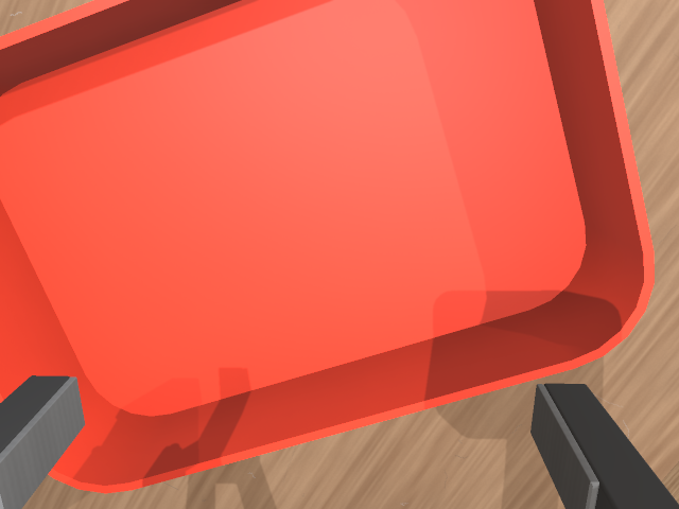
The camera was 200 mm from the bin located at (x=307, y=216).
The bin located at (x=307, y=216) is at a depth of 200 mm.
